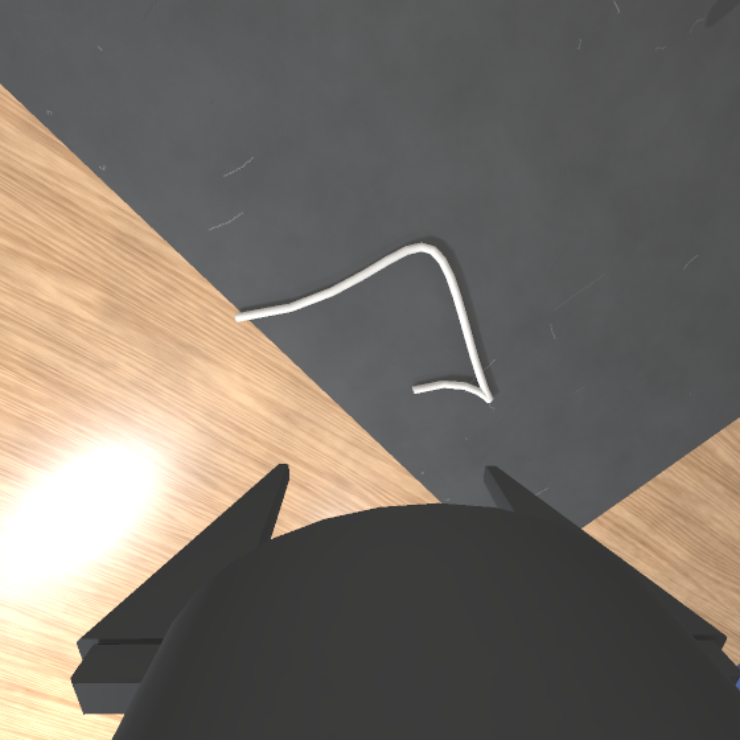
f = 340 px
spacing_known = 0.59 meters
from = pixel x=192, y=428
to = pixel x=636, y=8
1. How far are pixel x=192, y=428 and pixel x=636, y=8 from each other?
0.59 meters.
